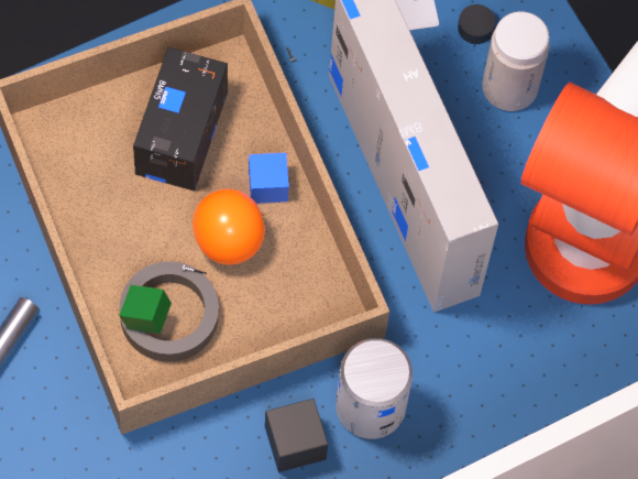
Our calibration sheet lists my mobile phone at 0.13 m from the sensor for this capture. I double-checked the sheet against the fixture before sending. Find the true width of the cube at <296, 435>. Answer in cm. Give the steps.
Depth ≈ 258.6 cm
Edges: (270, 442), (323, 427)
Apparent span = √((323 - 270)² + (442 - 427)²) = 55 px
Focal length ≈ 2520 px
True span = depth × apparent span / focal length = 258.6 × 55 / 2520 = 5.6 cm
